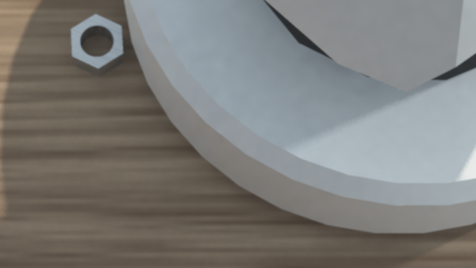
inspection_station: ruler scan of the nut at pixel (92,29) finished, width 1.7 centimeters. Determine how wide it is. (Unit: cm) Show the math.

Real span ≈ 1.7 cm (from the question)
There's nothing to calculate: the width is 1.7 cm.
